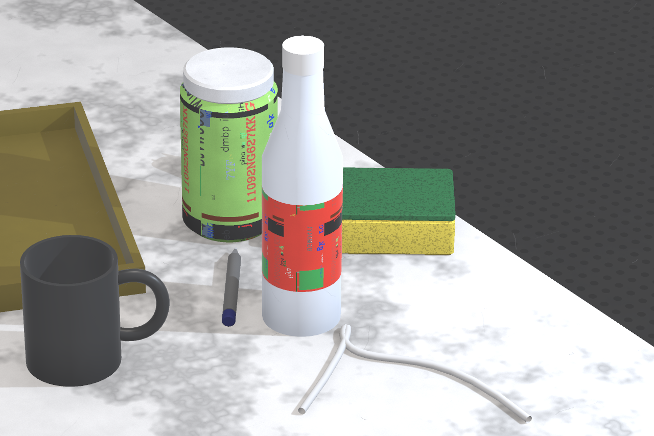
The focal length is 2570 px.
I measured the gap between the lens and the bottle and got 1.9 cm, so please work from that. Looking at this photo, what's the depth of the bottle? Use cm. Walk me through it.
1.9 cm can't be right, so I'll go by the picture.
True size ≈ 5.9 cm
Endpoints: (261, 186), (342, 186)
Size in the image = 342 - 261 = 81 px
Depth = focal length · true size / size in the image = 2570 · 5.9 / 81 = 187.2 cm
